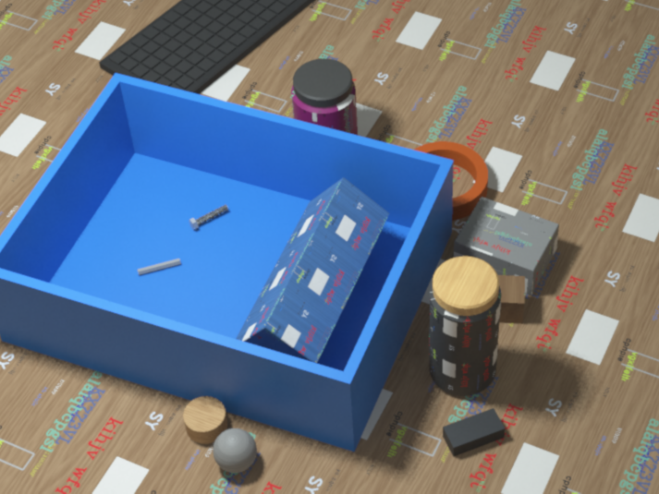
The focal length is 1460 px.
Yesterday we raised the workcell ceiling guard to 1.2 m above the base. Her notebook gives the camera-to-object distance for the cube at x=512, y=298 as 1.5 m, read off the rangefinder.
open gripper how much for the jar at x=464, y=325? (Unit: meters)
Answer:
About 0.07 m
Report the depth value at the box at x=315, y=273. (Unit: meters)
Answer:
About 1.46 m
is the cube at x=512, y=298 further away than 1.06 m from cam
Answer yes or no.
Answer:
Yes
